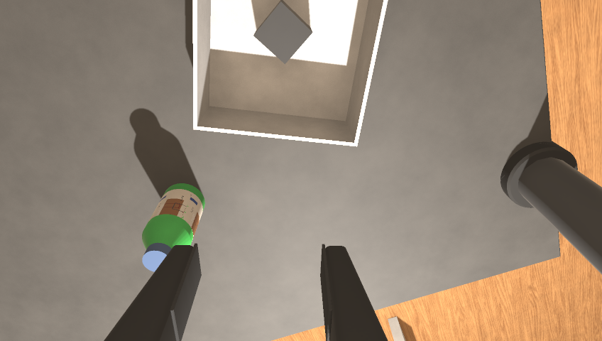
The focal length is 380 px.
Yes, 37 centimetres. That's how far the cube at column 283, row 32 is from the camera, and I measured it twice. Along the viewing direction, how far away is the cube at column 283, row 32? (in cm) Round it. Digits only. 37
